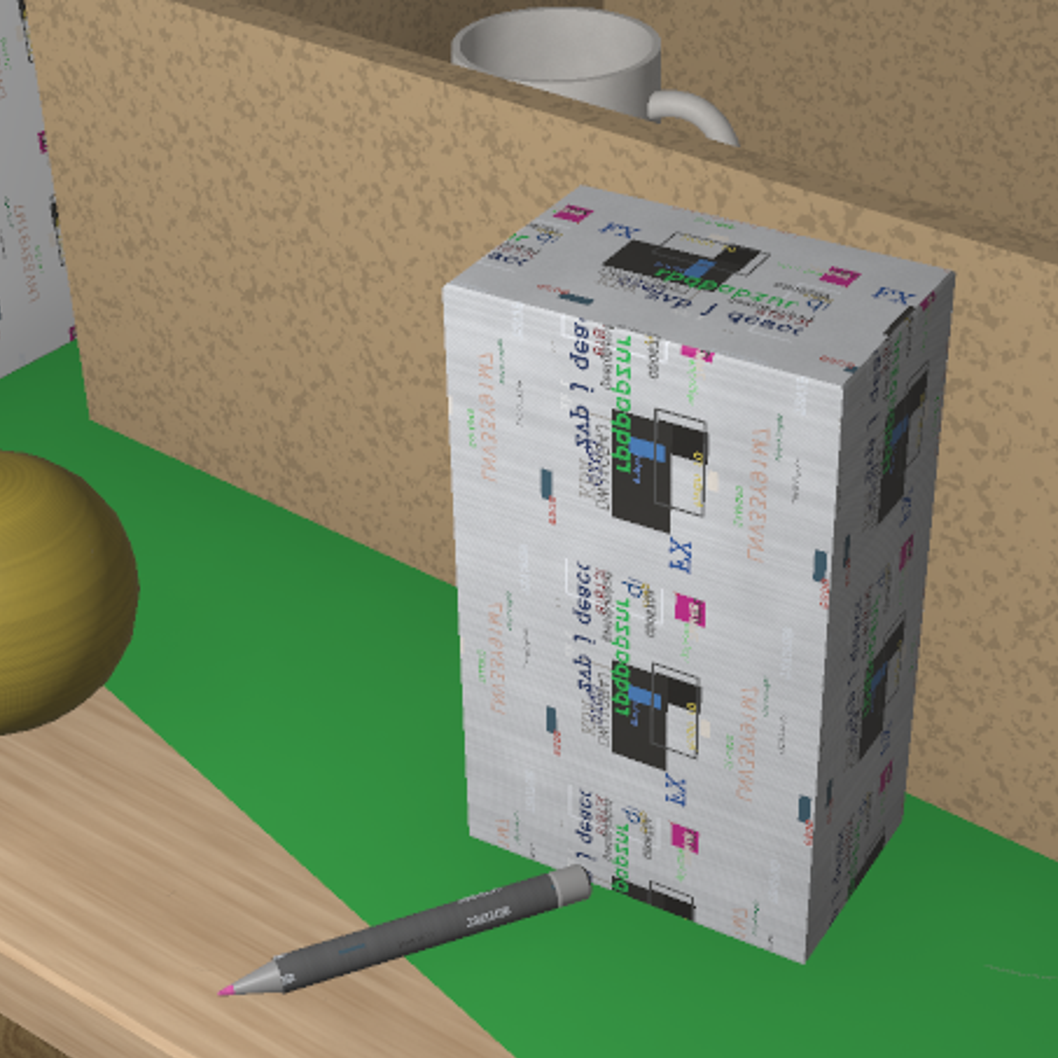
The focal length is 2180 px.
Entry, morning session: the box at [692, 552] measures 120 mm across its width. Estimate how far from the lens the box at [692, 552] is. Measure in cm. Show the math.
Actual size = 12.0 cm, as given
Edges: (456, 551), (923, 597)
Size in the image = √((923 - 456)² + (597 - 551)²) = 469 px
Depth = focal length · actual size / size in the image = 2180 · 12.0 / 469 = 55.8 cm
